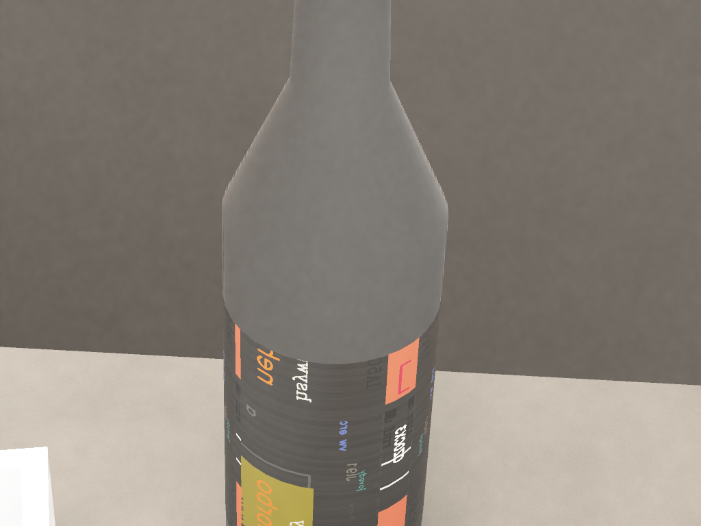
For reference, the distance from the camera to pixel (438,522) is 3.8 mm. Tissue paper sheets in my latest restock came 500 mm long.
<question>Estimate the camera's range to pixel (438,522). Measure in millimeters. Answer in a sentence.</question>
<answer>About 769 mm, going by the photo. Is 3.8 mm a typo?</answer>
